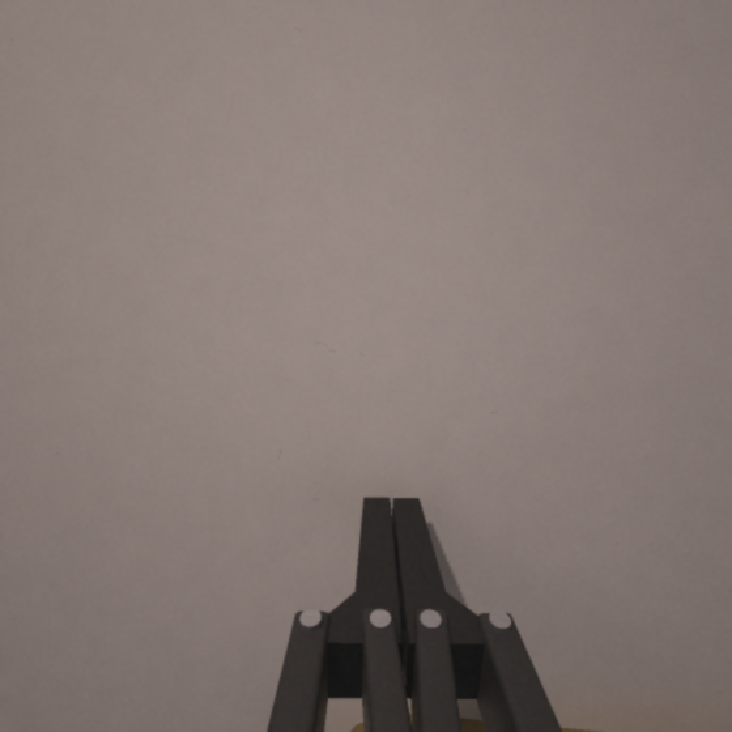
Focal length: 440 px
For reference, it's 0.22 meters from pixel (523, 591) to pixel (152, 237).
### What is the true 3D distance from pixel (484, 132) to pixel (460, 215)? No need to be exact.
0.03 meters.

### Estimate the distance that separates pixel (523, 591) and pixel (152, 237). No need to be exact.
0.22 meters.

